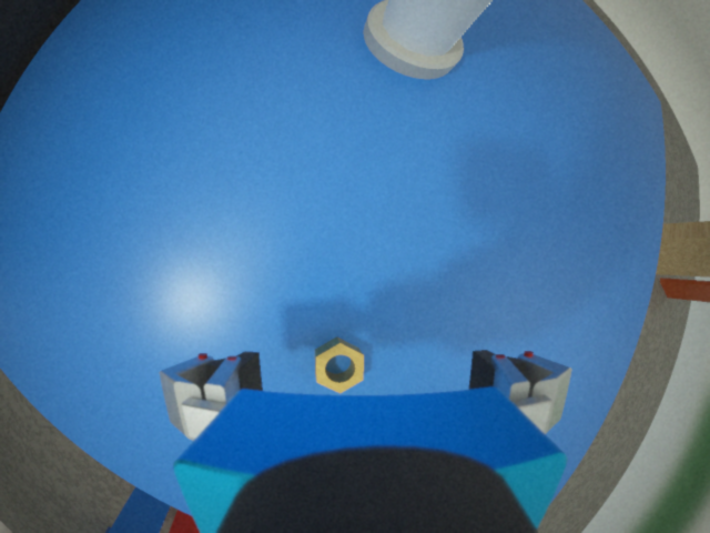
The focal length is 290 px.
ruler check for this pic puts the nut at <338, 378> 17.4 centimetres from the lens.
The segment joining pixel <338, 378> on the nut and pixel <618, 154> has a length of 40.1 centimetres.
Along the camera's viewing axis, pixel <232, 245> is 16.7 centimetres out.
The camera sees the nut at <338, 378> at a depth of 17.4 centimetres.
